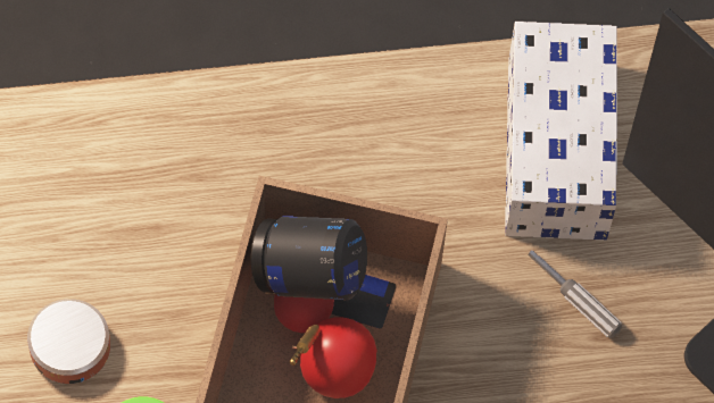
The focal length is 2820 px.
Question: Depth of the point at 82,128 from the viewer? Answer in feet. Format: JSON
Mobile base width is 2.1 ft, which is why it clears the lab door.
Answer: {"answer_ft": 10}

